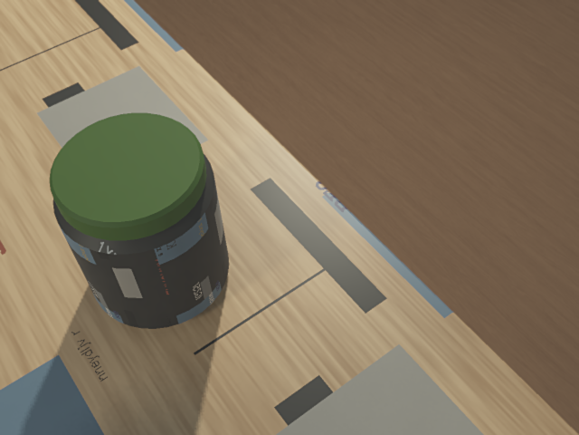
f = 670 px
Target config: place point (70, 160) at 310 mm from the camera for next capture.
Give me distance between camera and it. about 358 mm
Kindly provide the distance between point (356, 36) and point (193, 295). about 1751 mm
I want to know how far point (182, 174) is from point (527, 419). about 233 mm
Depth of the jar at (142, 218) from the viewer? about 333 mm
